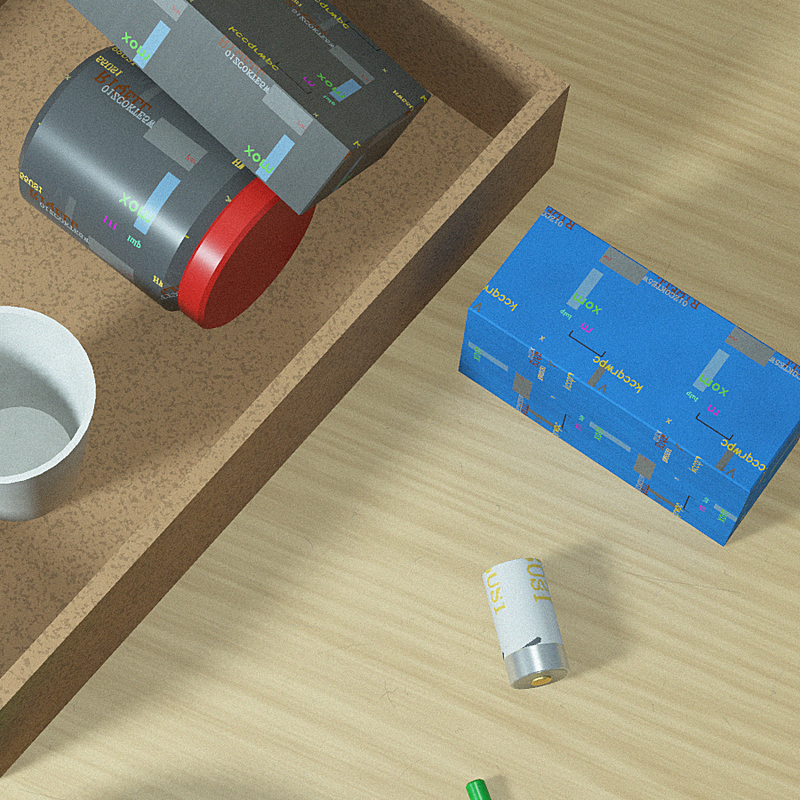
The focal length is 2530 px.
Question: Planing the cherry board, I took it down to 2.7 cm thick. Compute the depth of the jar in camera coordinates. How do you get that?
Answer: Real size ≈ 13.0 cm
Edges: (45, 103), (271, 282)
Size in the image = √((271 - 45)² + (282 - 103)²) = 288 px
Depth = focal length × real size / size in the image = 2530 × 13.0 / 288 = 114.2 cm
